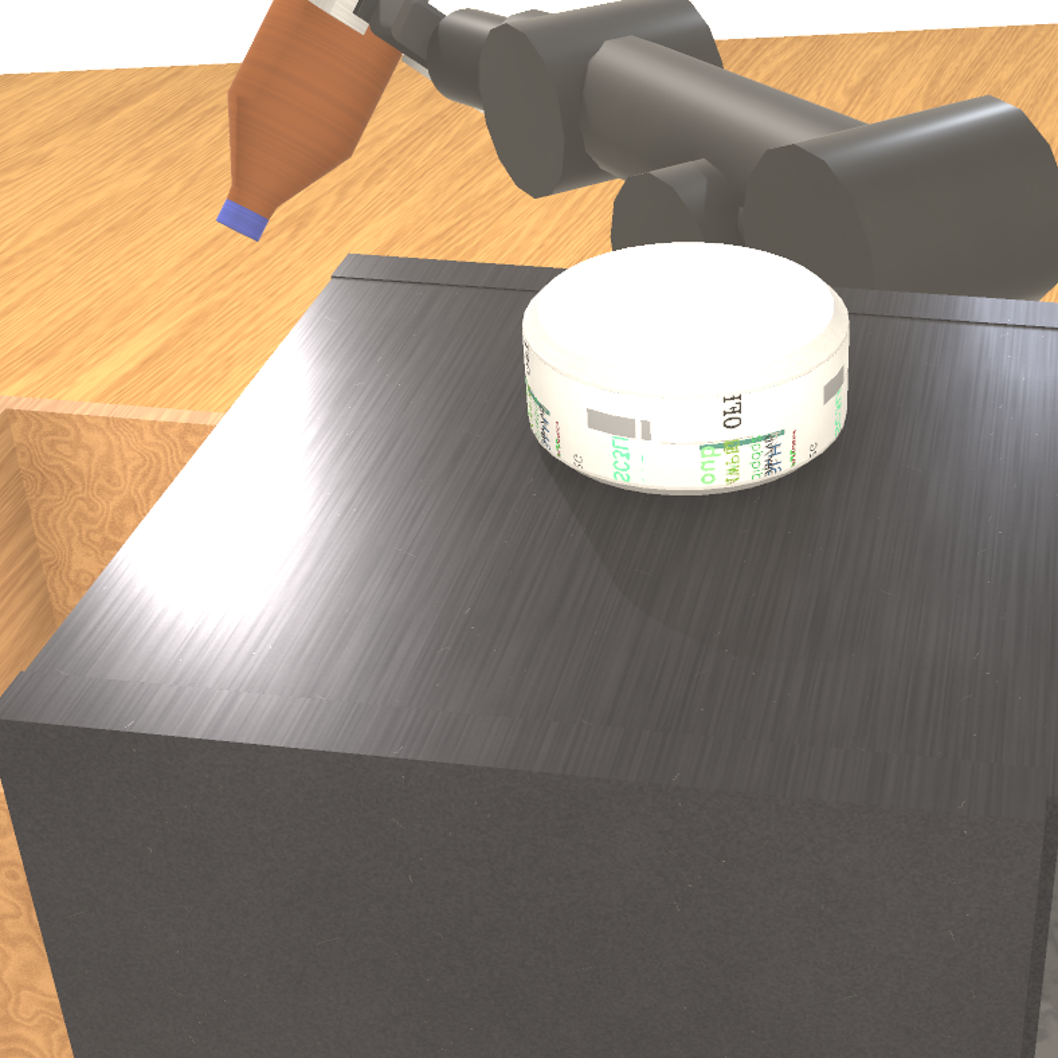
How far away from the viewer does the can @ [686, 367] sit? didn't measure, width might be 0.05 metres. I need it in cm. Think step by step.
Real size ≈ 8.2 cm
Edges: (525, 369), (847, 369)
Size in the image = 847 - 525 = 322 px
Focal length ≈ 1970 px
Distance = focal length · real size / size in the image = 1970 · 8.2 / 322 = 50.2 cm
